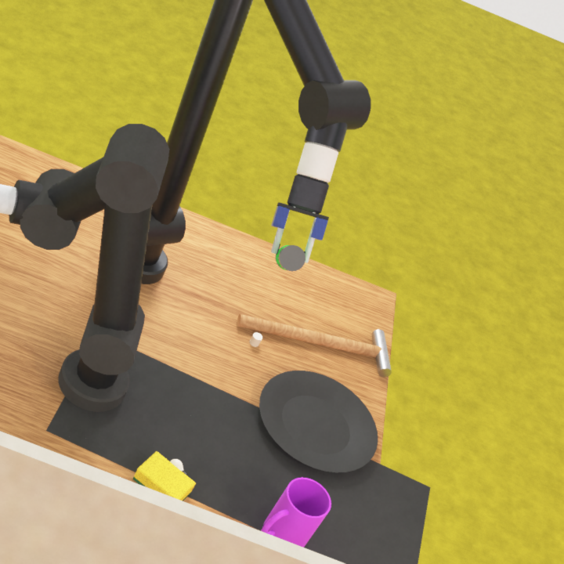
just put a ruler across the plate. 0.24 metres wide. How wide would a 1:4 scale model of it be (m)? 0.06 metres
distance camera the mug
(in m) around 1.85 metres
